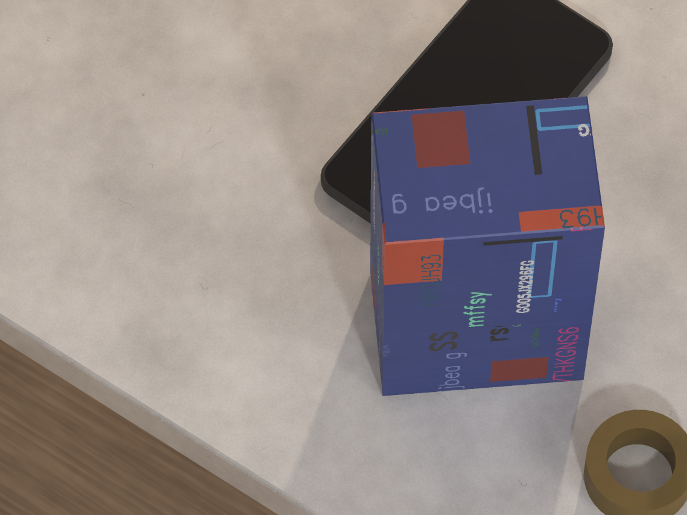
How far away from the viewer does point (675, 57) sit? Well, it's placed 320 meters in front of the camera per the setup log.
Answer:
That 320 meters doesn't fit this picture. I'd estimate 1.7 meters.
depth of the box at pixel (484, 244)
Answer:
Somewhere near 1.48 meters.
